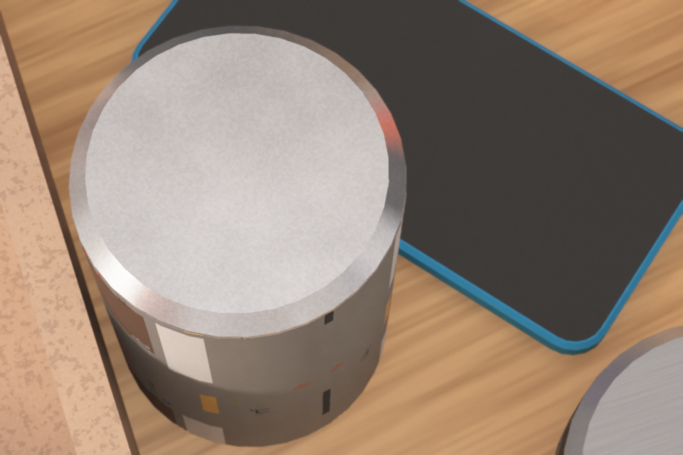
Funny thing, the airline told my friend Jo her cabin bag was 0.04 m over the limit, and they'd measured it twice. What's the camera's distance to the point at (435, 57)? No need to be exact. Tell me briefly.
0.48 m from the camera.

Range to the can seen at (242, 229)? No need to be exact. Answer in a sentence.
The depth is 0.36 m.

